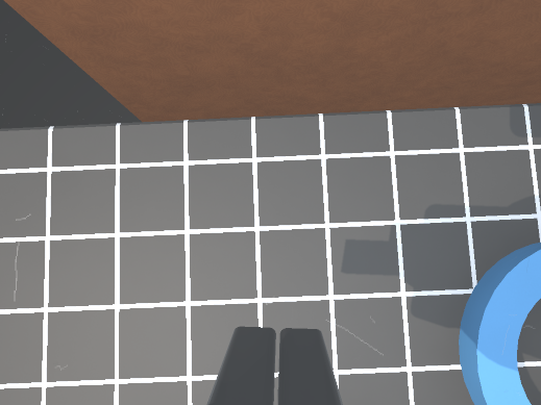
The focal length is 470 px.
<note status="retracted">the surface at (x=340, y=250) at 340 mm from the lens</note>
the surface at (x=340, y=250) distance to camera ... 251 mm
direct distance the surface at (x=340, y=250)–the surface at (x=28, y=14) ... 475 mm
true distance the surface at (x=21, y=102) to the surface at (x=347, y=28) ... 783 mm
